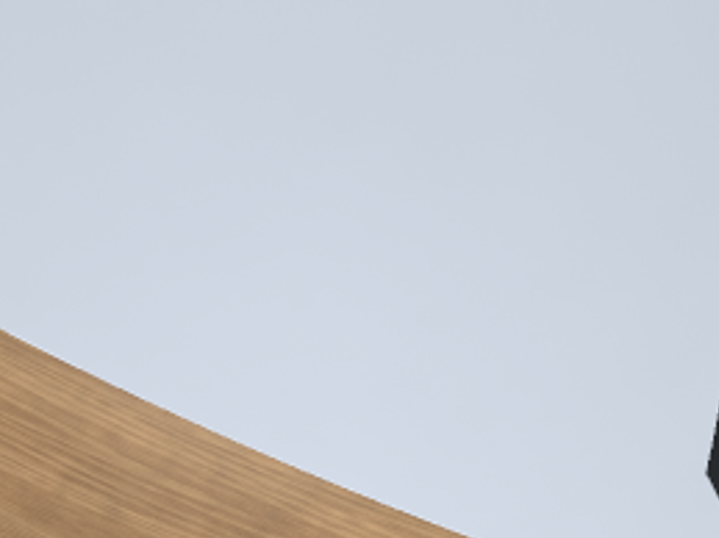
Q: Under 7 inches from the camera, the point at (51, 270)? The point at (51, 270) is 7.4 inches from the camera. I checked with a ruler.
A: no
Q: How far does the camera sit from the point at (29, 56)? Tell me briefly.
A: Depth: 6.6 inches.
